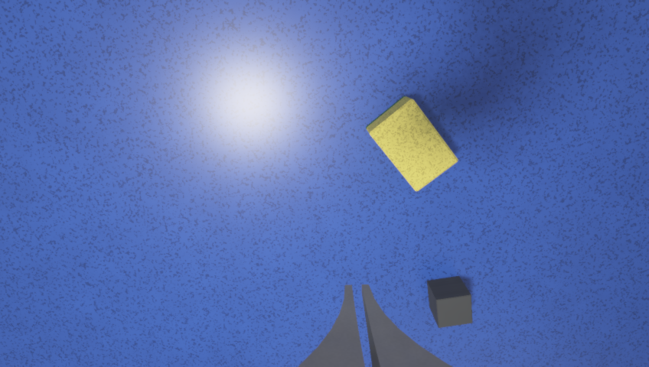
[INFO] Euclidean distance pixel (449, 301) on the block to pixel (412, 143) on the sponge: 20.2 cm
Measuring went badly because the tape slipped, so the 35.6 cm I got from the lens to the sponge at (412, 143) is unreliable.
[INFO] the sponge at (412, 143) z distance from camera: 37.5 cm
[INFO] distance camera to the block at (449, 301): 43.4 cm
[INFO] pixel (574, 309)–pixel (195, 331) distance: 51.9 cm
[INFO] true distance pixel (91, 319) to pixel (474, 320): 52.2 cm
